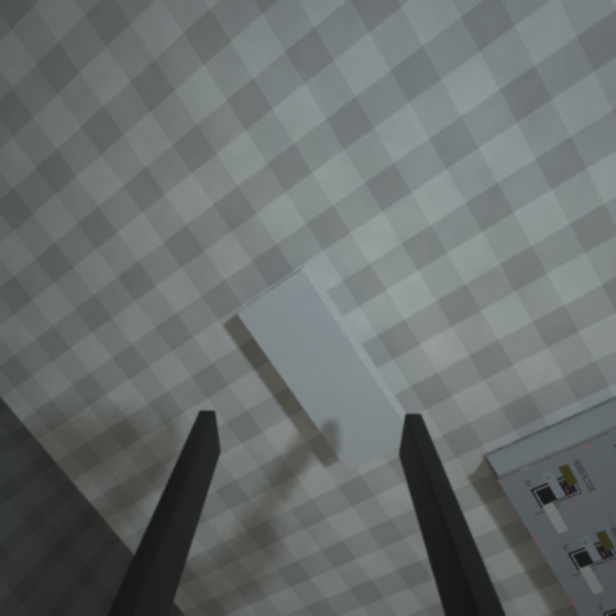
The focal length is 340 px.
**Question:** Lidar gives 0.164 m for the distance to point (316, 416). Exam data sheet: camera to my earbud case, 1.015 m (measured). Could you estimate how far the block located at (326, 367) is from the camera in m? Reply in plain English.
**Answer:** That's 0.158 m.

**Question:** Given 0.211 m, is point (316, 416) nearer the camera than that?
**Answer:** Yes.

